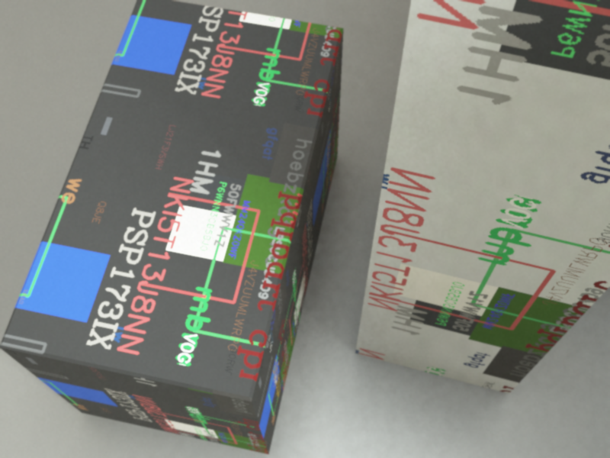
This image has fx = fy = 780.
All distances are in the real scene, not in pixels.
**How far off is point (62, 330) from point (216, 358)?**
4 centimeters

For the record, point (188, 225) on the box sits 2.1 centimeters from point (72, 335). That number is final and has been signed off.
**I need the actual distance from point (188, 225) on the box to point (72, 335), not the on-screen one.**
2.1 centimeters

